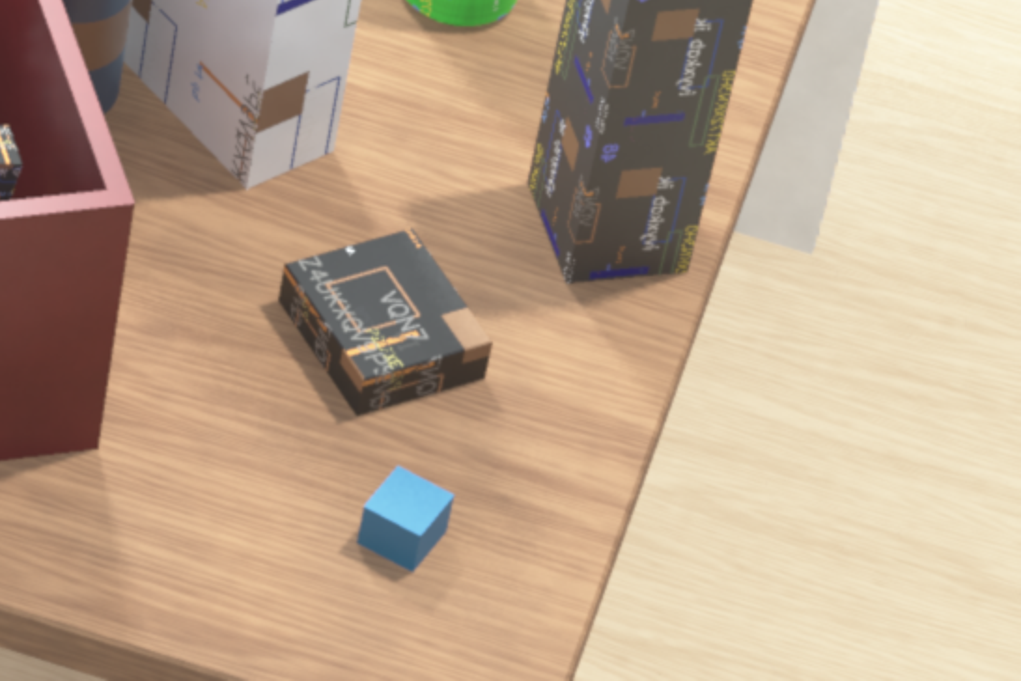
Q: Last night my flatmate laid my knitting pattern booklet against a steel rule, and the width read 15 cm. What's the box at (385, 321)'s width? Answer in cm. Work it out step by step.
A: Distance ≈ 301.8 cm
Opposite edges: (322, 362), (447, 278)
Span in the image = sqrt((447 - 322)^2 + (362 - 278)^2) = 151 px
Focal length ≈ 6070 px
Actual span = distance * span in the image / focal length = 301.8 * 151 / 6070 = 7.5 cm
